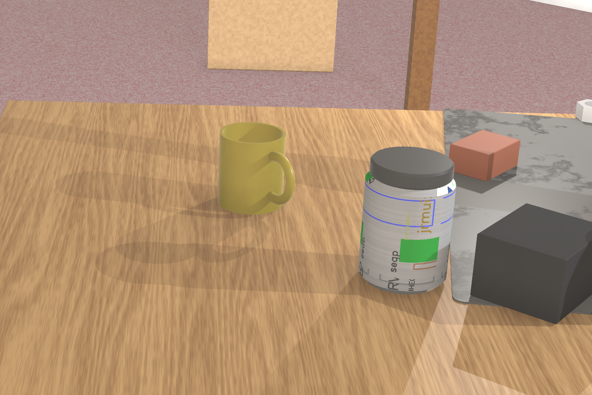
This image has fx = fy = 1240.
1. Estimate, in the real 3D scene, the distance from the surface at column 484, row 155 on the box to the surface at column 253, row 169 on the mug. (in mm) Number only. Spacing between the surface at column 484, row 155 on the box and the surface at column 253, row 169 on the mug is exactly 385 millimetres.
385
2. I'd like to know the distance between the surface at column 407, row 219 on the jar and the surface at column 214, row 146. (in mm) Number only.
576
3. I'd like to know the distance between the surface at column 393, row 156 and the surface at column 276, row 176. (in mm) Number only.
257
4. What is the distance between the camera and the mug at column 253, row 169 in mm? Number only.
1693
